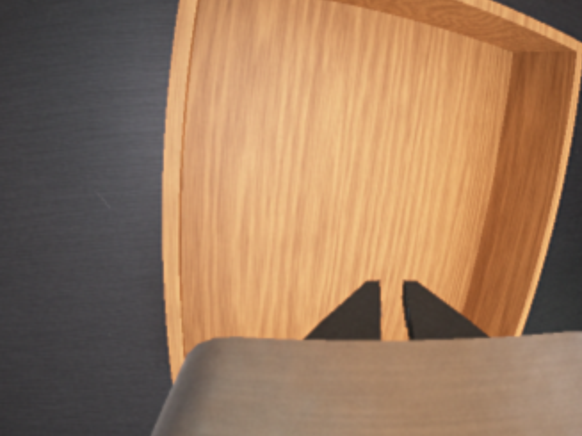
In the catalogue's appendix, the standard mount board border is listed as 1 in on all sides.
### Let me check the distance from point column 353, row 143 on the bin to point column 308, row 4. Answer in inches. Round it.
Around 3 in.

